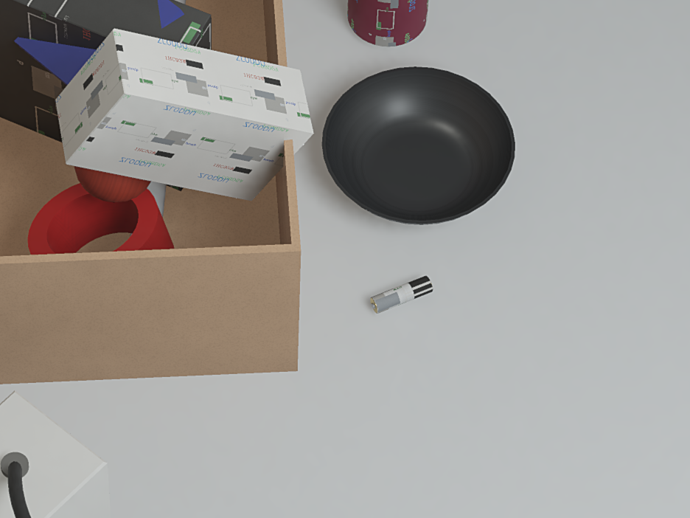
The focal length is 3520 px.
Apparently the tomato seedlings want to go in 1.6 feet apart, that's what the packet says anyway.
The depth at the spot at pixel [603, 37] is 9.8 feet.
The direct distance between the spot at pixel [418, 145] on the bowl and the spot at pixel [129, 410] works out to 1.1 feet.
